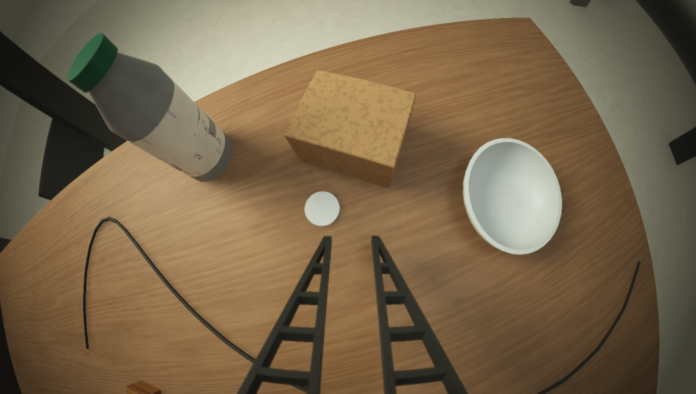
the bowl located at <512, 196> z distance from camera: 18 cm
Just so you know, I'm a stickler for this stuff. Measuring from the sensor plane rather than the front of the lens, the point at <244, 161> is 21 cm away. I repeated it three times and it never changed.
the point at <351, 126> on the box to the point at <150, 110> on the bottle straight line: 12 cm
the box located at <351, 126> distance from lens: 16 cm
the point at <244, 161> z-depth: 21 cm
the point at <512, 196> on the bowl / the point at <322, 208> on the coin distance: 15 cm
